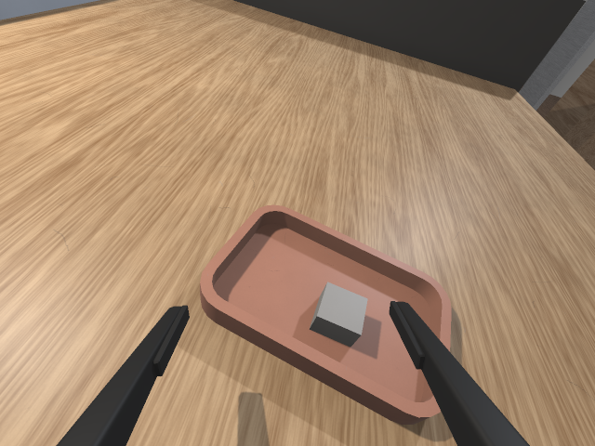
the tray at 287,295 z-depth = 19.7 centimetres
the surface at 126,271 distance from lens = 18.7 centimetres
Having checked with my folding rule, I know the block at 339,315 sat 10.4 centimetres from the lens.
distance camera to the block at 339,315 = 10.4 centimetres
